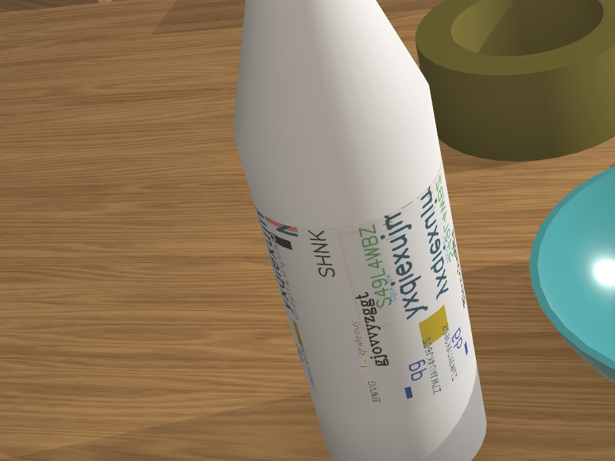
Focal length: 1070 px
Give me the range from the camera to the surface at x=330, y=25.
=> 28.7 cm.
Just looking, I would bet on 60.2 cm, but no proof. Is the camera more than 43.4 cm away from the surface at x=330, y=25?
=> No.
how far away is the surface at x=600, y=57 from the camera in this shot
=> 49.7 cm.
